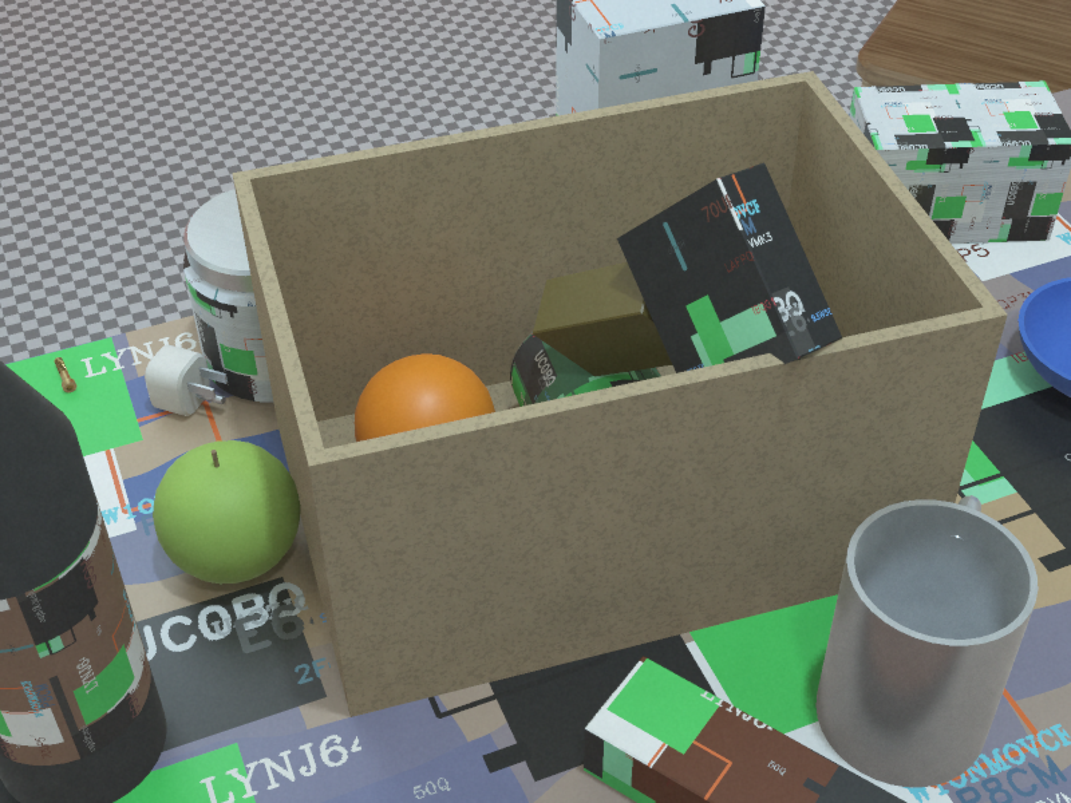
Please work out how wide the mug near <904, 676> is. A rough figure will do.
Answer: 3 inches or so.
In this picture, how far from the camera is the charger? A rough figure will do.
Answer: It's 32 inches away.
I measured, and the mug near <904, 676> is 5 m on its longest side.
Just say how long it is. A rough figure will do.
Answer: It looks closer to 5 inches, so I'd double-check that 5 m.
